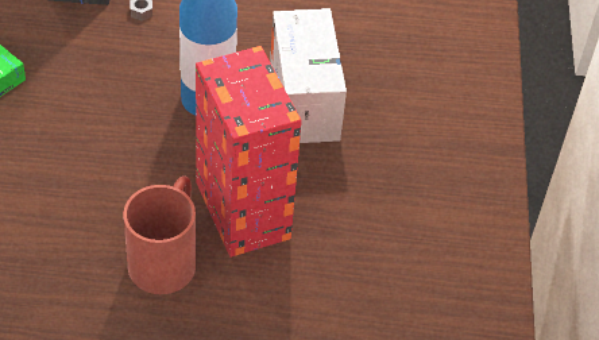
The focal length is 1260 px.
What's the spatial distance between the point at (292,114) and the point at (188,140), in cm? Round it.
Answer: roughly 24 cm
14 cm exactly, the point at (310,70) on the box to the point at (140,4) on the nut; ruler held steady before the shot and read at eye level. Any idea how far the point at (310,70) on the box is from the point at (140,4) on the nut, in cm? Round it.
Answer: According to the information above, 14 cm.
